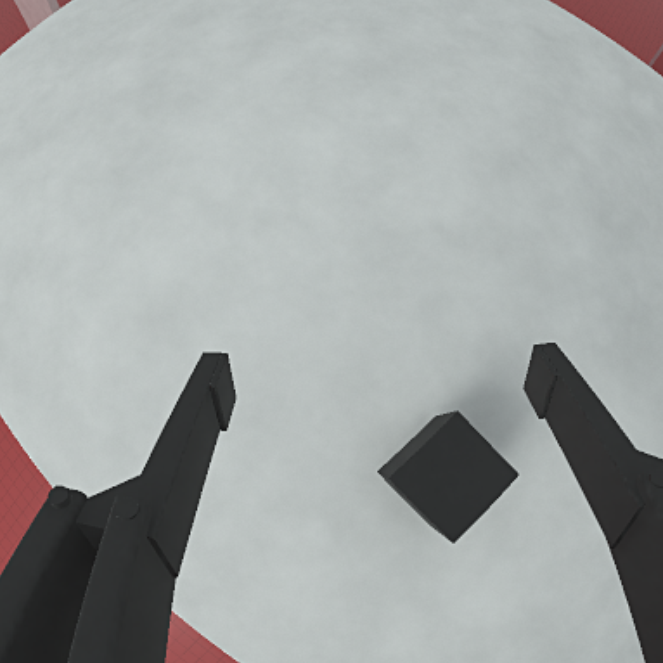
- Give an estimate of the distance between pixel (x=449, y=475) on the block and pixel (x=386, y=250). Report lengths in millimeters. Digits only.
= 160
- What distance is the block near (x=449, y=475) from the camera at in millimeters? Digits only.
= 215
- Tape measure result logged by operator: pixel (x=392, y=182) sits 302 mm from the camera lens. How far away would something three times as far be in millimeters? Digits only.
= 906
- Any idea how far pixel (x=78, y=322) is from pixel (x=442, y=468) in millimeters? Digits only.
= 250
